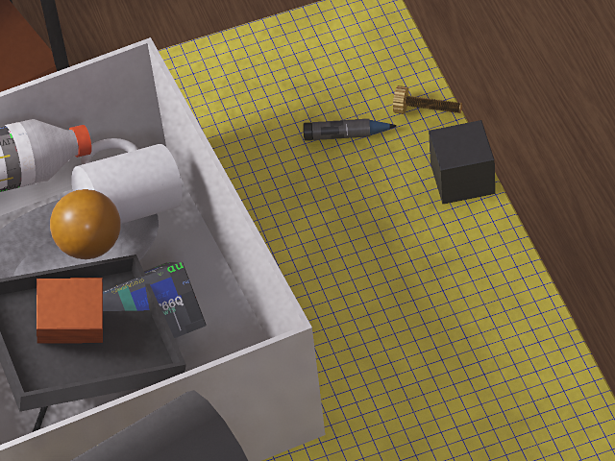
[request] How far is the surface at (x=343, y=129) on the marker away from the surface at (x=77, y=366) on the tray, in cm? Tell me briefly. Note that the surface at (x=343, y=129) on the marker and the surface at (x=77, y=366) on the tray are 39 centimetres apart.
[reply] 39 centimetres, as you mentioned.
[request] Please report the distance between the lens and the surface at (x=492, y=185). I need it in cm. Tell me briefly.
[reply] The camera is 218 centimetres from the surface at (x=492, y=185).
